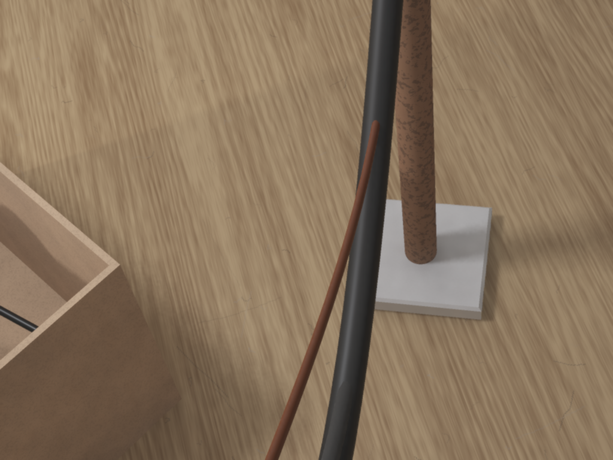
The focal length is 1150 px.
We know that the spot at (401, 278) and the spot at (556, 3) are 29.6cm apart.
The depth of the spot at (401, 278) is 79.4cm.
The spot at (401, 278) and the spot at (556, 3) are 29.6cm apart.
